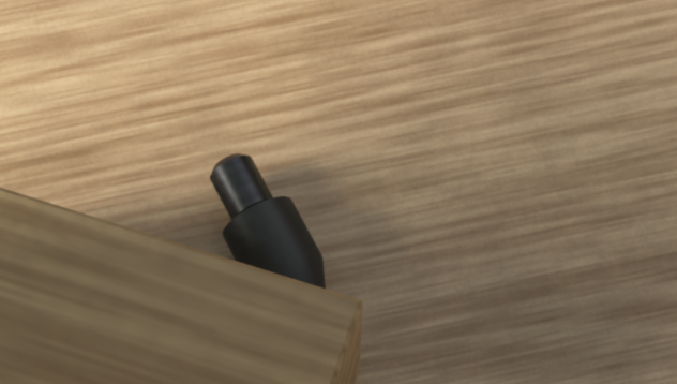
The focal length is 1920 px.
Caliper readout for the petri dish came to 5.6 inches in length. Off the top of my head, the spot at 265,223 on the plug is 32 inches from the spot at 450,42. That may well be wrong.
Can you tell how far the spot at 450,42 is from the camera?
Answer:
16.7 inches
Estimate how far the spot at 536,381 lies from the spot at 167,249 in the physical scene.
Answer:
3.4 inches
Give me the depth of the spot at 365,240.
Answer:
16 inches
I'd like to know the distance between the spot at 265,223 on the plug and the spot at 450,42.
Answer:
2.6 inches
